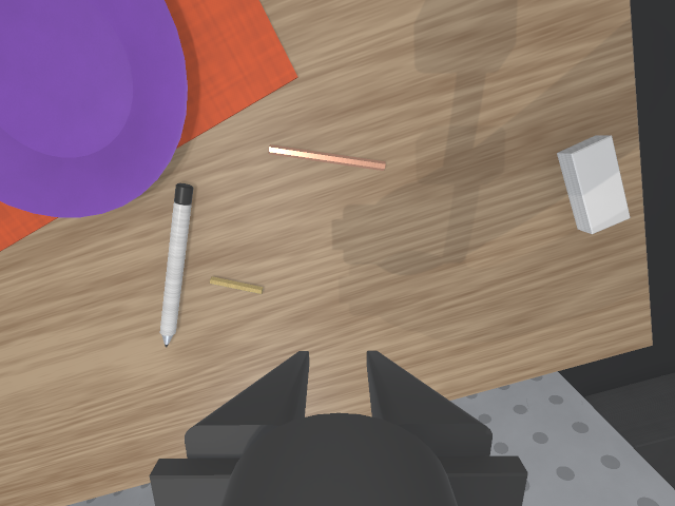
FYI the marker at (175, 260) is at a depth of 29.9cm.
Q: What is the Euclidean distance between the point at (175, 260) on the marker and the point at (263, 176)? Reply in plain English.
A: I get 10.3cm.
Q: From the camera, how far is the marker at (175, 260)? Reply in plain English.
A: It's 29.9cm away.
